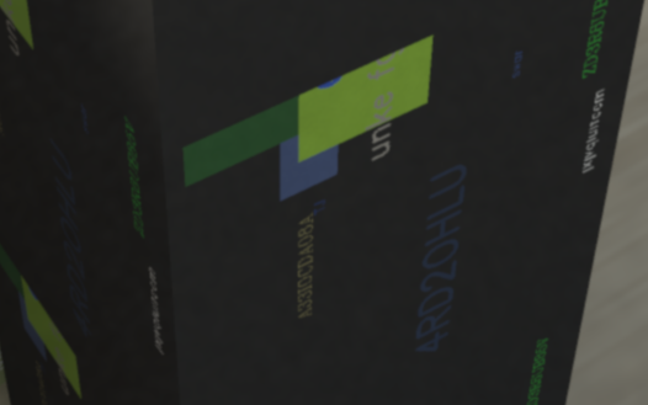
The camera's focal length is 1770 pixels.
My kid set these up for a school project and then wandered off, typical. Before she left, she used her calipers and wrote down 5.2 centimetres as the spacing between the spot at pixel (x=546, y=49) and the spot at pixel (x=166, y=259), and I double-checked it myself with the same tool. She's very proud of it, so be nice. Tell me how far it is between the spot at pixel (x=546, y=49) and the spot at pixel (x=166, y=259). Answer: Based on your figure, 5.2 centimetres.
